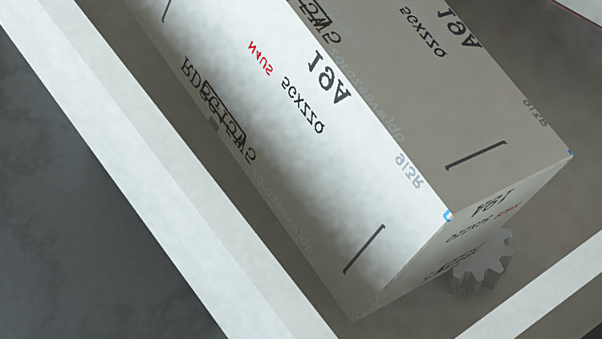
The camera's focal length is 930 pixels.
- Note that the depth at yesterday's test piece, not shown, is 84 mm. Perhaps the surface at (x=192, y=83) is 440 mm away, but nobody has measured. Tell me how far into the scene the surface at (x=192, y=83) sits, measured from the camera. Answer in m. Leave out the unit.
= 0.381
